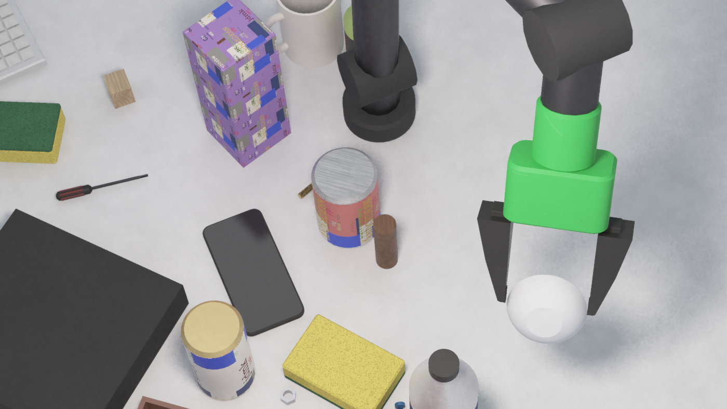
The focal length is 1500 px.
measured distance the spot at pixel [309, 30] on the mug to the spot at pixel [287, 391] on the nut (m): 0.4
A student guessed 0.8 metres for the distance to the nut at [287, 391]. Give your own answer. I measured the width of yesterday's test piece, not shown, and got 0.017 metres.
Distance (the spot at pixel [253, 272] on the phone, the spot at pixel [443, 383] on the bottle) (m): 0.3
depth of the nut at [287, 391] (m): 1.6
